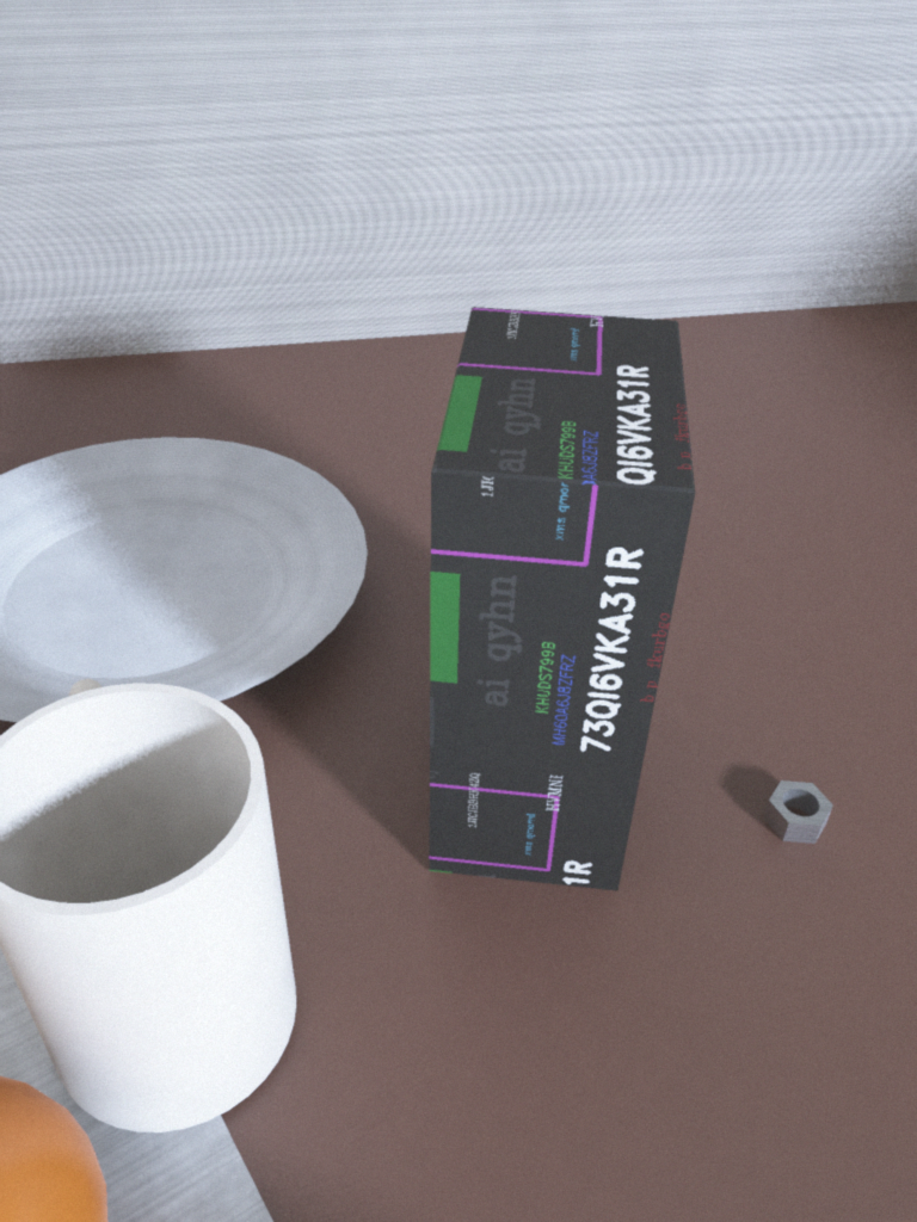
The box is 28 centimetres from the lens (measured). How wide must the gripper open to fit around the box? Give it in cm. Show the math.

Distance = 28.0 cm (from the question)
Edge pixels: (431, 591), (672, 607)
Apparent span = √((672 - 431)² + (607 - 591)²) = 242 px
Focal length ≈ 1070 px
True span = distance · apparent span / focal length = 28.0 · 242 / 1070 = 6.3 cm
